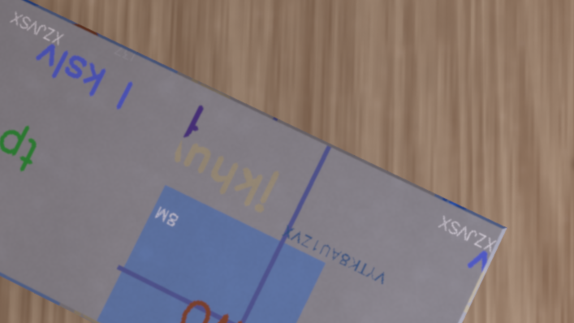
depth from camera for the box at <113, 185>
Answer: The distance between the lens and the box at <113, 185> is 36.6 cm.
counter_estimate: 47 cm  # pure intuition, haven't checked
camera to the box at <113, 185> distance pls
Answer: The camera depth at the box at <113, 185> is 36.6 cm.
